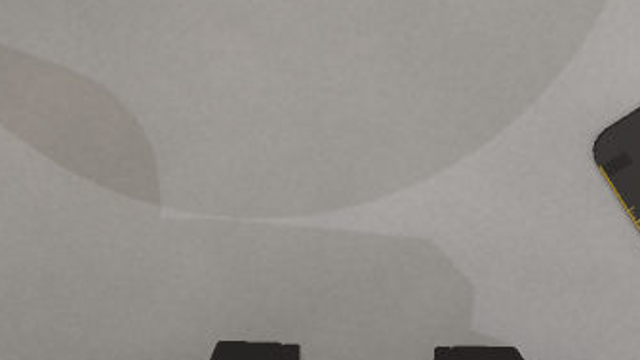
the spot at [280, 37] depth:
110 mm.
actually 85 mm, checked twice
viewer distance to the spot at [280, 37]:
85 mm.
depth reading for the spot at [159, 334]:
94 mm.
